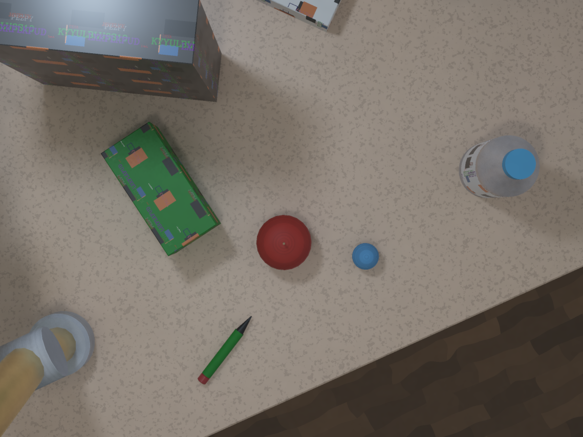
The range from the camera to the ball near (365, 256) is 1.065 m.
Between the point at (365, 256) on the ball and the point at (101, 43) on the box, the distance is 0.402 m.
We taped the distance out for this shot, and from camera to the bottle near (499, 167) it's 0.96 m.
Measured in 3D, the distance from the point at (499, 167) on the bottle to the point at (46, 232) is 0.51 m.
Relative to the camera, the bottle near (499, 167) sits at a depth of 0.96 m.
